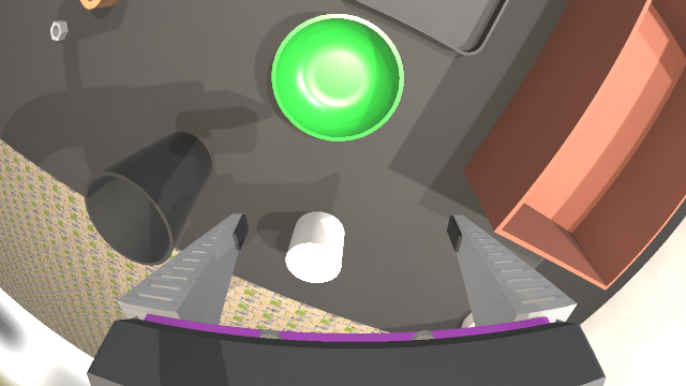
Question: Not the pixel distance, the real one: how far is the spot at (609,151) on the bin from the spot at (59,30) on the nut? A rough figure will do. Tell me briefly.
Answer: It comes to 0.56 metres.

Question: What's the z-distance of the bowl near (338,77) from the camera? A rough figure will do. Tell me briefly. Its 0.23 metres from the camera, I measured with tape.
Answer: 0.23 metres, as you mentioned.

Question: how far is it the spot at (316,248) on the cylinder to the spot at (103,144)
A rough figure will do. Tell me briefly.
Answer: I get 0.26 metres.

